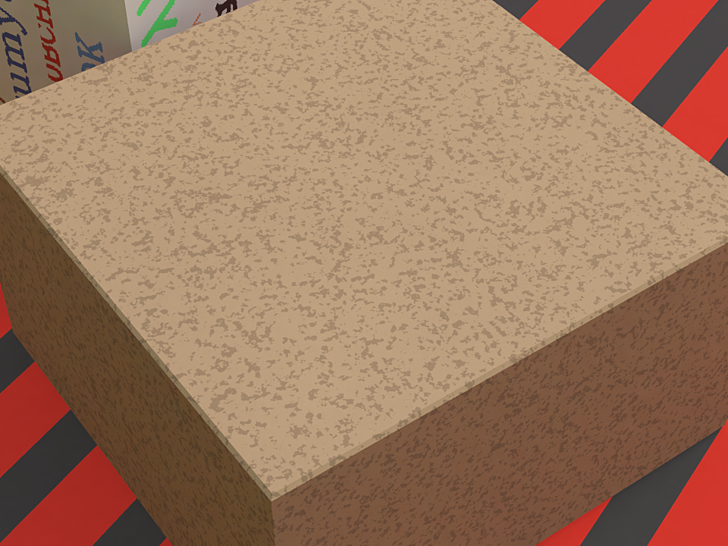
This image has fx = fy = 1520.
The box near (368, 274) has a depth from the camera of 31cm.
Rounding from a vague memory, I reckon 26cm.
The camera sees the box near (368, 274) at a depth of 31cm.
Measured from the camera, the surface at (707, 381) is 35cm away.
